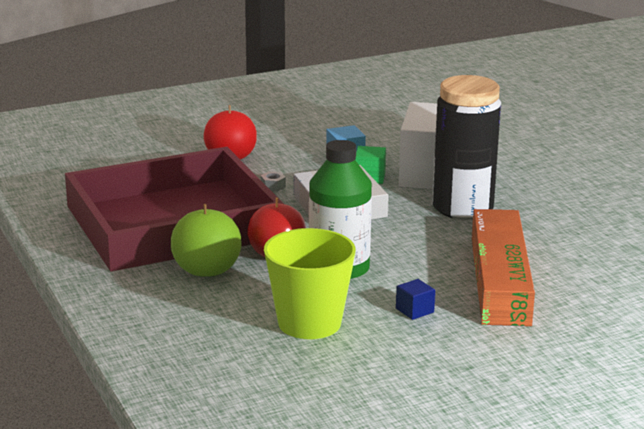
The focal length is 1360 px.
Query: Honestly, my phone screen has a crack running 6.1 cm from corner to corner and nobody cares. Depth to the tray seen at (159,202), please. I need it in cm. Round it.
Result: 154 cm
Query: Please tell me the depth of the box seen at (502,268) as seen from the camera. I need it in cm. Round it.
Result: 132 cm
